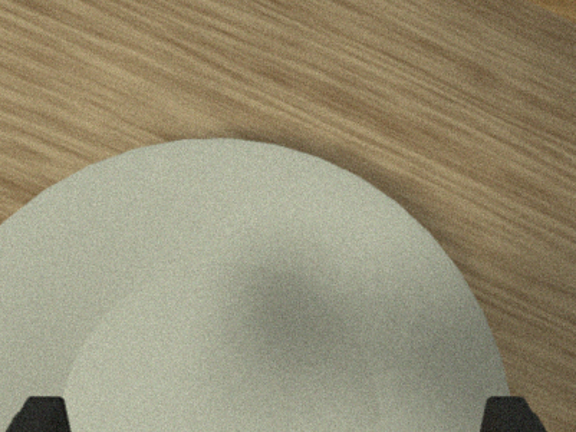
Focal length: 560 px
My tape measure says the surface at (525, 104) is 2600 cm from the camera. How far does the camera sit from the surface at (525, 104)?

It looks closer to 27.2 cm, so I'd double-check that 2600 cm.

